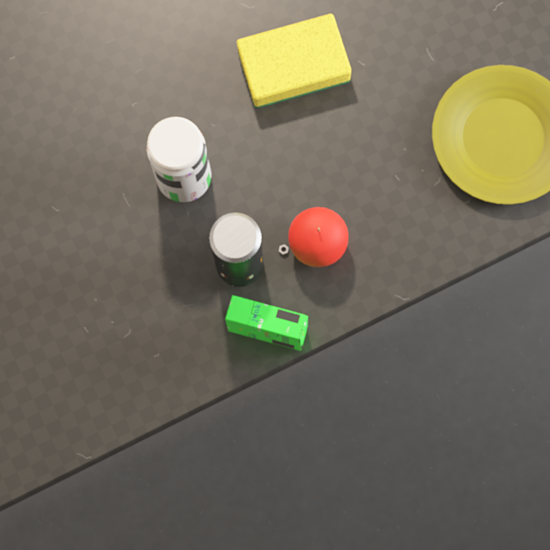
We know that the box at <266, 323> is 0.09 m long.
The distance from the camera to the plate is 1.79 m.
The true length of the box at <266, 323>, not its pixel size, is 0.09 m.
